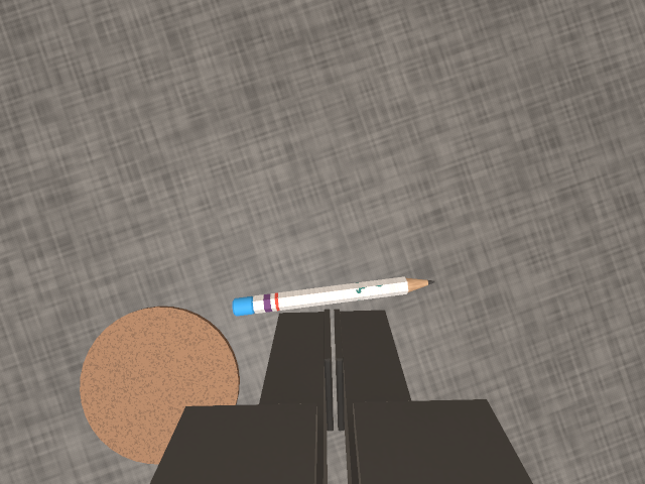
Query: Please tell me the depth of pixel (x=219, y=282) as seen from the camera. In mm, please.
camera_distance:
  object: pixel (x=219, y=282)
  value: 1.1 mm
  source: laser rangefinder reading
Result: That 1.1 mm doesn't fit this picture. I'd estimate 209 mm.
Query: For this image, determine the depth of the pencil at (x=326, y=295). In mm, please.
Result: 201 mm
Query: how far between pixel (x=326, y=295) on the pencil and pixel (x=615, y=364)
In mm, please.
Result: 182 mm
